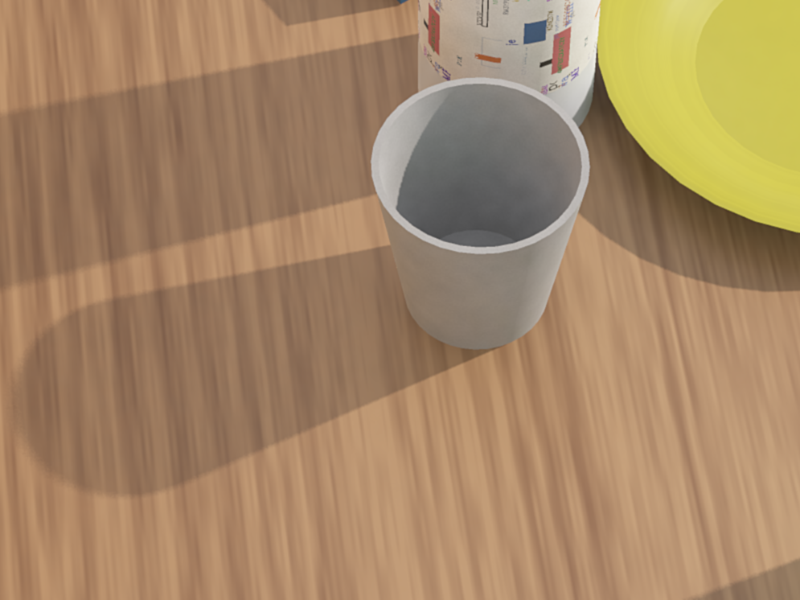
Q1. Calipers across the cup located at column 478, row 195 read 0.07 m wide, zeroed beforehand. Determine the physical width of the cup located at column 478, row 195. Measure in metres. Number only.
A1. 0.07

